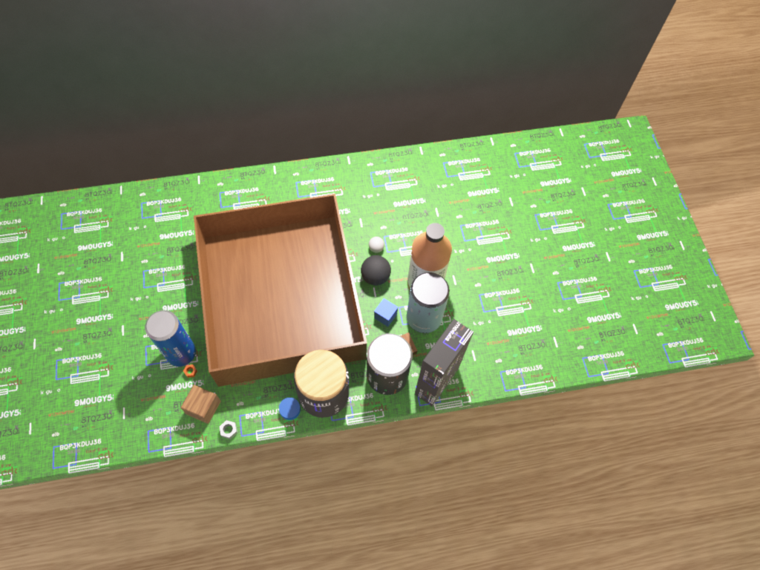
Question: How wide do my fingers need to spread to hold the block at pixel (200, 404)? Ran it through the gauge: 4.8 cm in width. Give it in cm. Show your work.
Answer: Actual size ≈ 4.8 cm (your figure)
No estimate is needed, so the answer is 4.8 cm.
